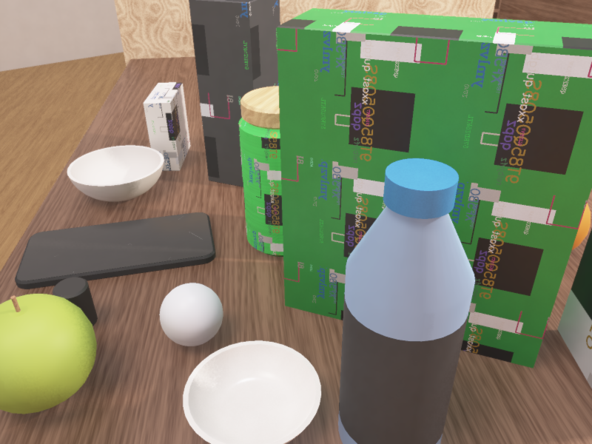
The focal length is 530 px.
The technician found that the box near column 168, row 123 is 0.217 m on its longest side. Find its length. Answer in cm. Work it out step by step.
Physical size ~ 21.7 cm (your figure)
There's nothing to calculate: the length is 21.7 cm.
